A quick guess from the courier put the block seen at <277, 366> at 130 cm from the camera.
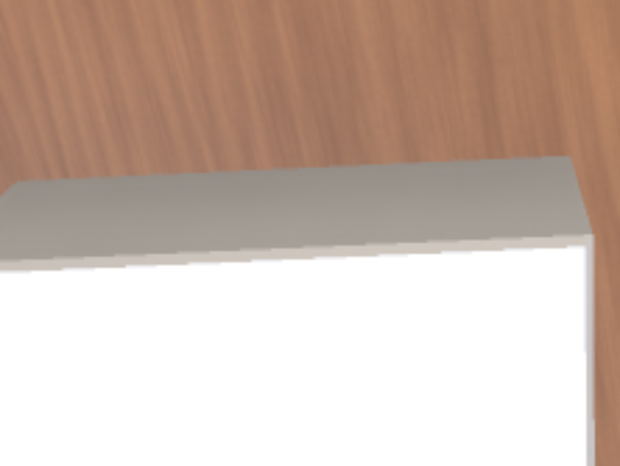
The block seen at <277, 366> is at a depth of 13.5 cm.
